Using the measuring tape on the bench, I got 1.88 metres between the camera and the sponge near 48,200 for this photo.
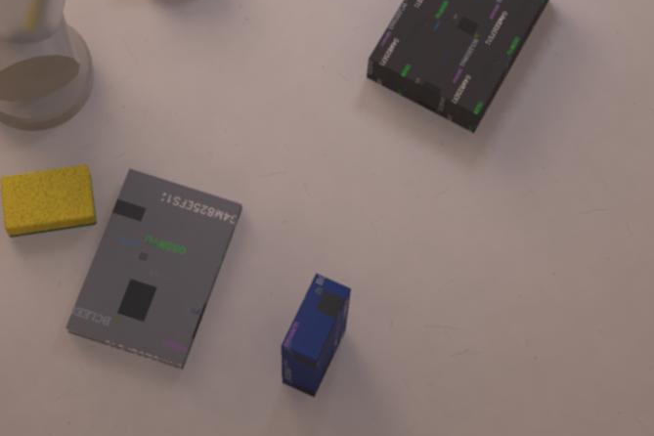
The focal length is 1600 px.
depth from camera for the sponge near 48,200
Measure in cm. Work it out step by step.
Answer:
Depth = 188.0 cm (given)
Answer: 188.0 cm
